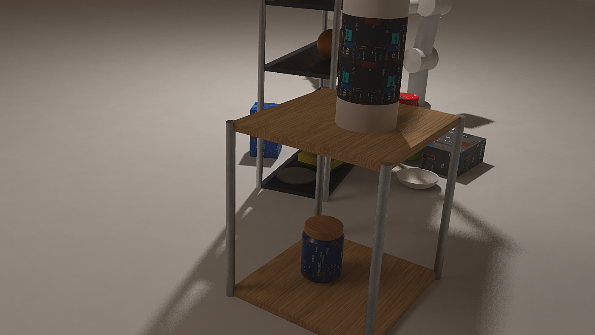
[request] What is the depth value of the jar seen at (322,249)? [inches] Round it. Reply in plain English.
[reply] Approximately 37 inches.
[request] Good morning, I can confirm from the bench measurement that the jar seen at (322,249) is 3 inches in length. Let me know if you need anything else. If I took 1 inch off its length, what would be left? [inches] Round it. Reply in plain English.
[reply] It works out to 2 inches.
